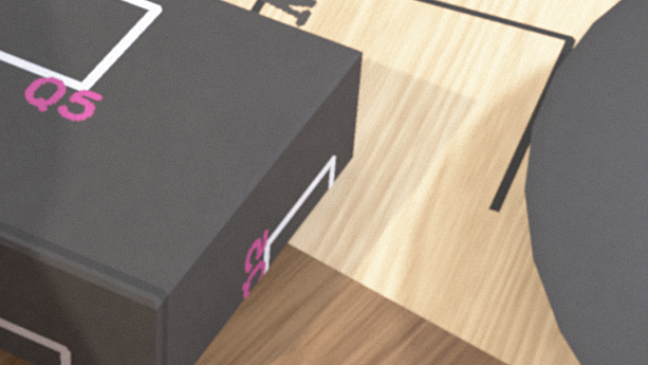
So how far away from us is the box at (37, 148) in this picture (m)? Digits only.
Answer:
0.374
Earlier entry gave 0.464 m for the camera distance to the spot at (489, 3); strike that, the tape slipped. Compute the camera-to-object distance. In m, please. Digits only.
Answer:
0.454
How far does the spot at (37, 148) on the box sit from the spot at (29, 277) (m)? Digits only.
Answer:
0.025
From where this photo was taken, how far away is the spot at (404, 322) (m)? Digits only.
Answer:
0.387
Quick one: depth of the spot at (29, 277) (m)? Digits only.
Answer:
0.36
